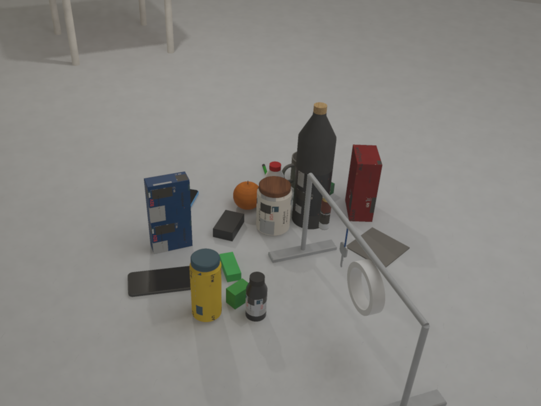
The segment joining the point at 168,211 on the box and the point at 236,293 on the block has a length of 25 cm.
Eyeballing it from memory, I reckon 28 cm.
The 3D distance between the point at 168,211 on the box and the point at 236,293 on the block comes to 25 cm.
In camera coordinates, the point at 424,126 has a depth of 188 cm.
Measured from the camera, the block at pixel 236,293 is 114 cm away.
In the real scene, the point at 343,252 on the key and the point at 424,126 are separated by 93 cm, point to point.
